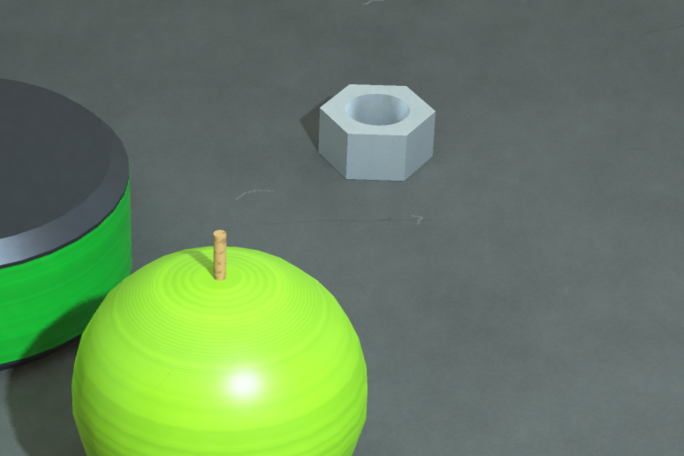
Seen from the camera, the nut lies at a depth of 0.566 metres.
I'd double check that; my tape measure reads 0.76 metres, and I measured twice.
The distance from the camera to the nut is 0.76 metres.
